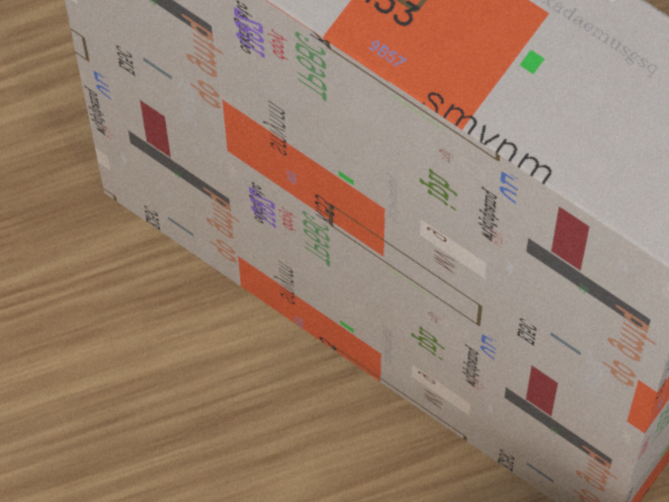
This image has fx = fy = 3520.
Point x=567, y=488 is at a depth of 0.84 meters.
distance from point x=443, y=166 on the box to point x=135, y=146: 0.15 meters
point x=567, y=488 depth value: 0.84 meters
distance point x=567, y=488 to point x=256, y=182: 0.12 meters
